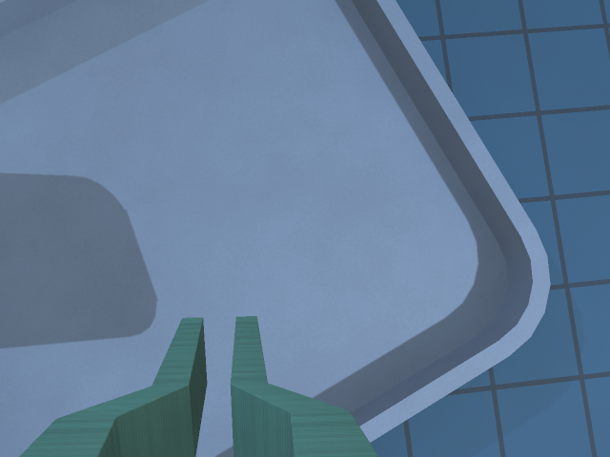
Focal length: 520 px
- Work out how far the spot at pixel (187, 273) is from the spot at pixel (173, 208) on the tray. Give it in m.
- Approximately 0.023 m
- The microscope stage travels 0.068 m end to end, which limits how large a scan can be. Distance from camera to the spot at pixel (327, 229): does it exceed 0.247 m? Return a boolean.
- False
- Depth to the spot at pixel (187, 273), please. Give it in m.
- Approximately 0.176 m
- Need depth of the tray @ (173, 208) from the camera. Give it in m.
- Approximately 0.178 m
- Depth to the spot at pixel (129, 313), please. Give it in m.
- Approximately 0.172 m
